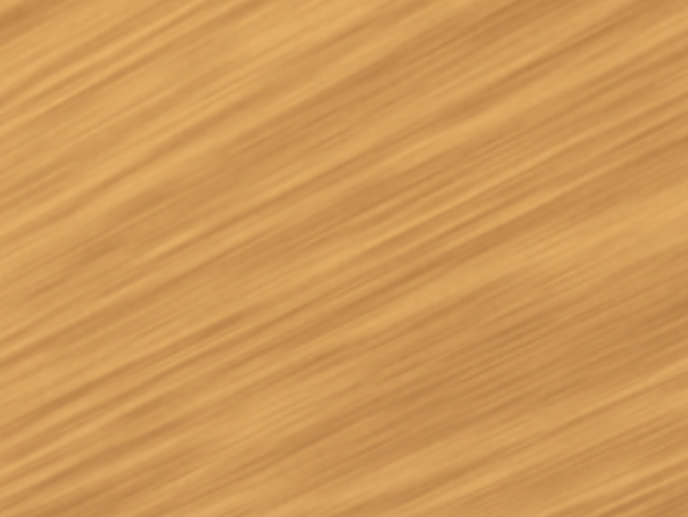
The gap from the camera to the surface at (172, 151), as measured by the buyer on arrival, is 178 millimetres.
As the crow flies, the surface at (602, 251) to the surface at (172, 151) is 62 millimetres.
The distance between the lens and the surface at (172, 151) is 178 millimetres.
